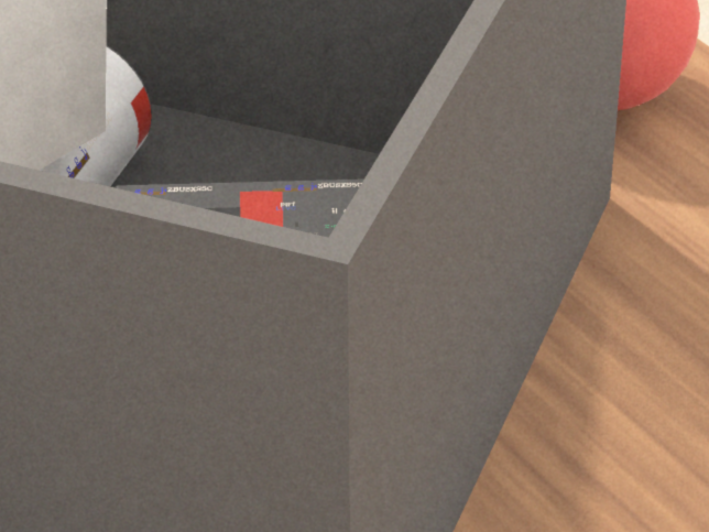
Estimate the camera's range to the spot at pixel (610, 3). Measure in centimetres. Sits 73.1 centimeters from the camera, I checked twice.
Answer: It's 73.1 centimeters away.
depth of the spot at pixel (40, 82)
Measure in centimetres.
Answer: 69.3 centimeters.
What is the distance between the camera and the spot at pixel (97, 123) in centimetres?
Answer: It's 73.7 centimeters away.
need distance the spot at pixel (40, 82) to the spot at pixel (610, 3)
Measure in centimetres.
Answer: Straight line: 18.4 centimeters.
